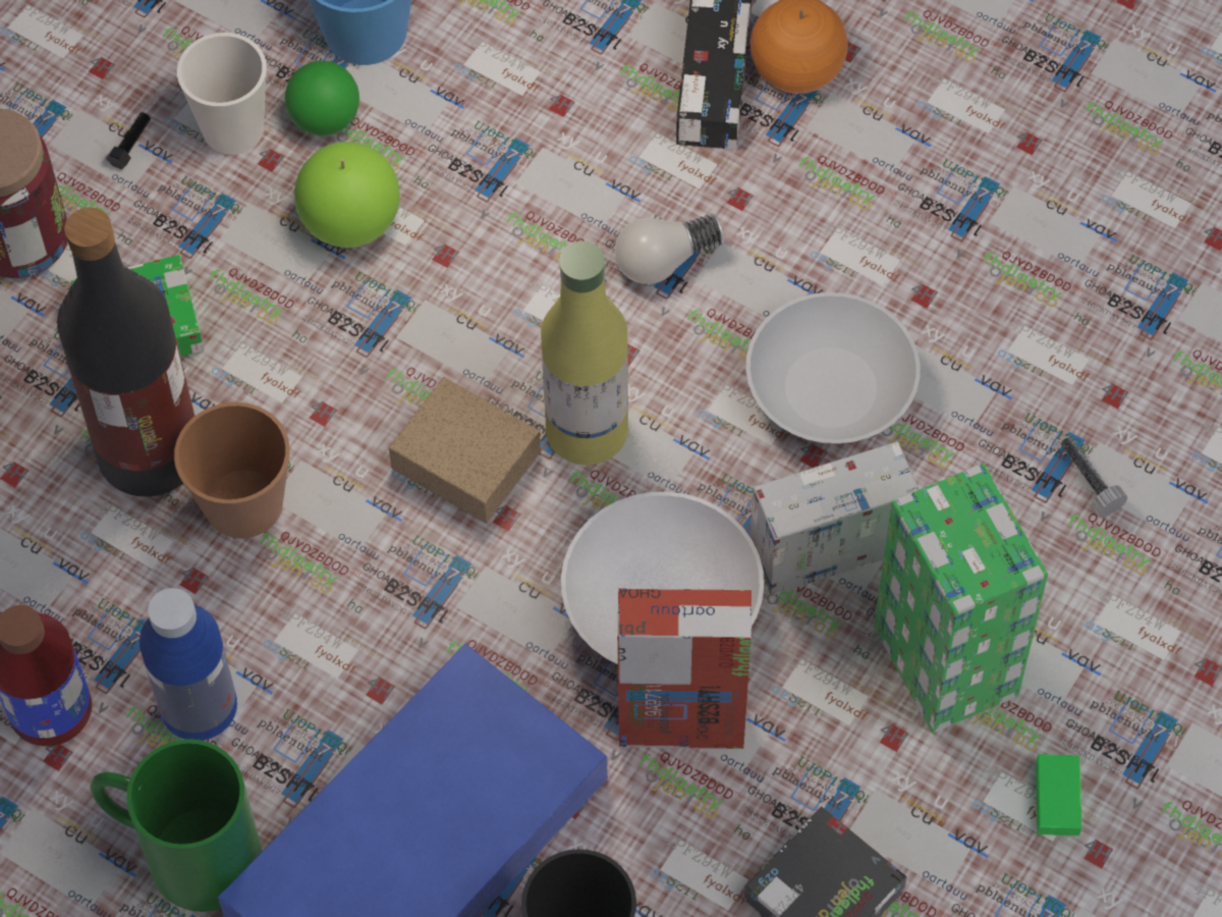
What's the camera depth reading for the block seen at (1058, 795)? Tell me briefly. The range from the camera to the block seen at (1058, 795) is 2.25 meters.
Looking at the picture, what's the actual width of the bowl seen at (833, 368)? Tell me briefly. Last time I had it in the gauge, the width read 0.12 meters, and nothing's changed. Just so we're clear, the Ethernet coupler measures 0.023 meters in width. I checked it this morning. Edge to edge, the bowl seen at (833, 368) spans 0.12 meters.
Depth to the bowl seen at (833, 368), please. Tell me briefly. Along the camera's viewing axis, the bowl seen at (833, 368) is 2.32 meters out.
